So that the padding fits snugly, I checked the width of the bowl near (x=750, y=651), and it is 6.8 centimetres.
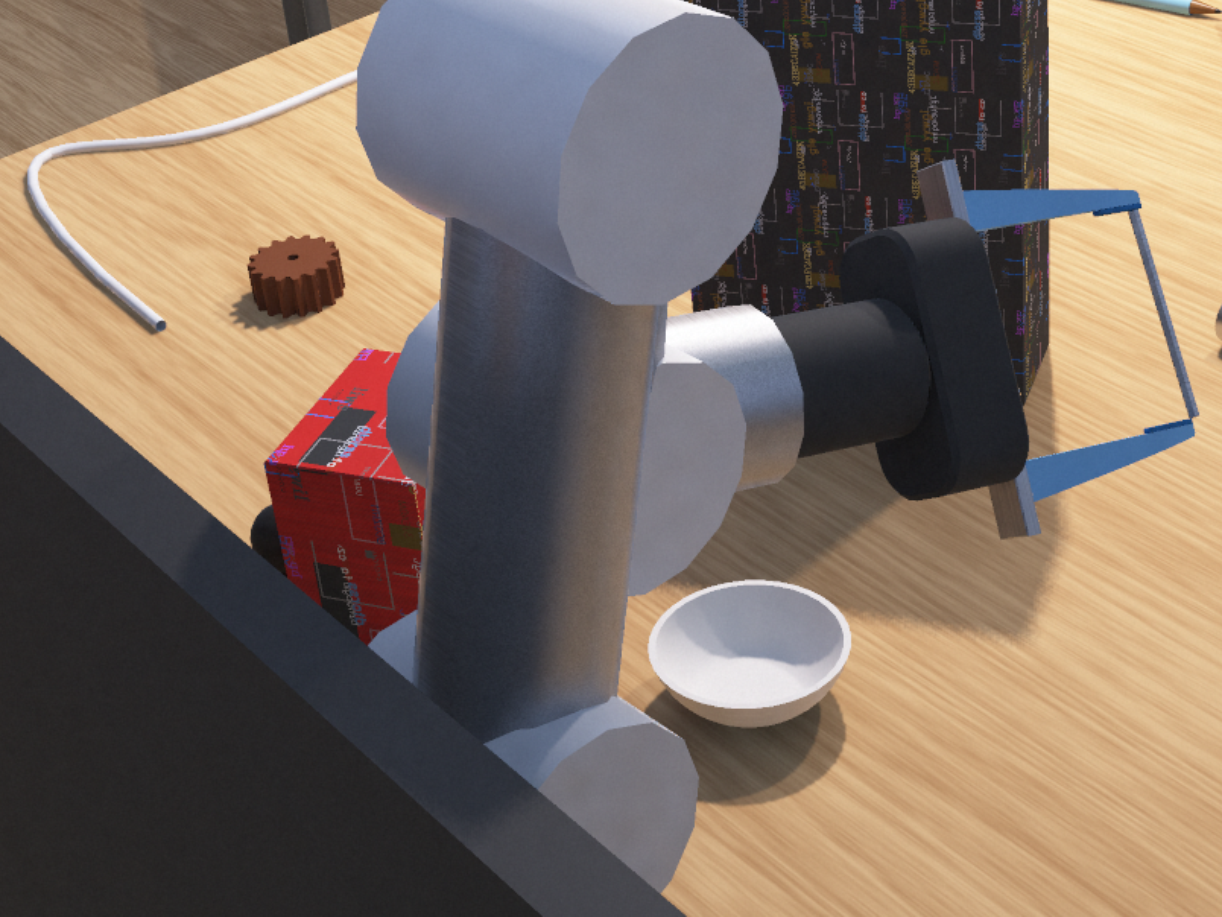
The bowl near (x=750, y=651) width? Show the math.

Real span ≈ 6.8 cm (from the question)
No estimate is needed, so the answer is 6.8 cm.
